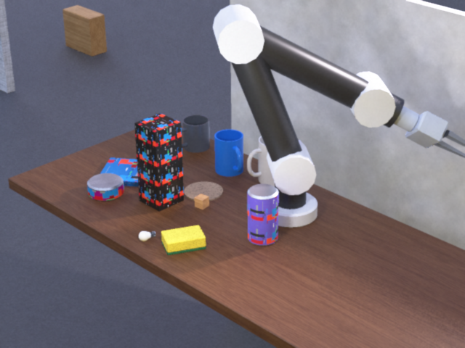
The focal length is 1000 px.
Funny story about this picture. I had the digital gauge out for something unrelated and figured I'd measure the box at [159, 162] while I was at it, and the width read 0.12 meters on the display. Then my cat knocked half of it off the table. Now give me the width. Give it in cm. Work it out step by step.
True size = 12.0 cm (your figure)
No estimate is needed, so the answer is 12.0 cm.
